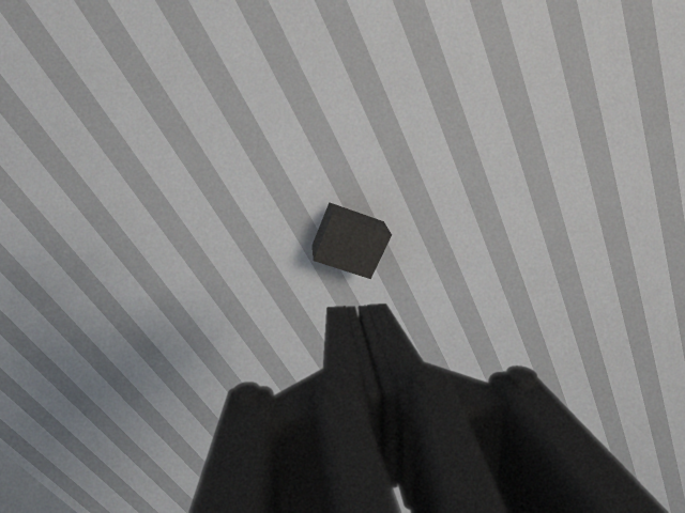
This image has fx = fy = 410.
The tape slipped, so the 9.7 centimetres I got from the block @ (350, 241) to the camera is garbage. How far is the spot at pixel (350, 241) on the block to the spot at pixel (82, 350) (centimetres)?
The 3D distance between the spot at pixel (350, 241) on the block and the spot at pixel (82, 350) comes to 18.7 cm.
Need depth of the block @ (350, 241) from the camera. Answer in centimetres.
The block @ (350, 241) has a depth from the camera of 21.8 cm.
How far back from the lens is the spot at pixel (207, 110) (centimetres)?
The camera is separated from the spot at pixel (207, 110) by 20.3 cm.
